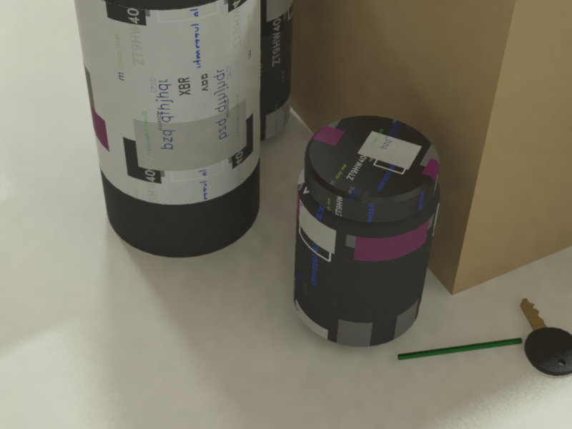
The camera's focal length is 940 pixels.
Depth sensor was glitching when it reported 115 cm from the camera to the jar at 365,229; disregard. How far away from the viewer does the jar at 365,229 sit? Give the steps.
Physical size ~ 6.3 cm
Edge pixels: (296, 228), (433, 234)
Apparent size = sqrt((433 - 296)**2 + (234 - 228)**2) = 137 px
Depth = focal length * physical size / apparent size = 940 * 6.3 / 137 = 43.2 cm
